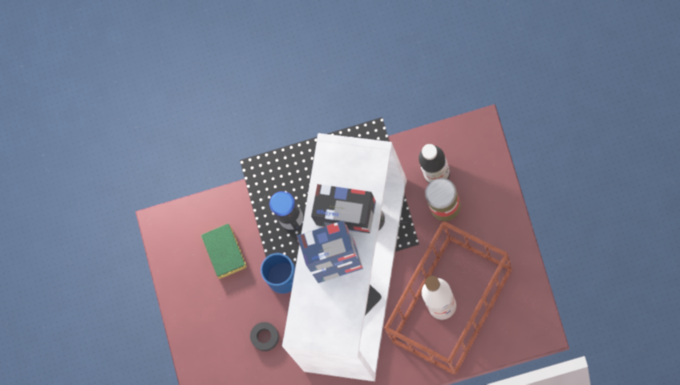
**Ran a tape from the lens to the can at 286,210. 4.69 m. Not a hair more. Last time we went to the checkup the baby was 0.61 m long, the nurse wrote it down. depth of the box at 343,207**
The camera is 4.42 m from the box at 343,207.

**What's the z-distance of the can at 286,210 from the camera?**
4.69 m, going by the figure you gave.

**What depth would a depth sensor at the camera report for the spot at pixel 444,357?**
That's 4.56 m.

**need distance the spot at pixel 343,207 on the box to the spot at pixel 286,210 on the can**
0.29 m

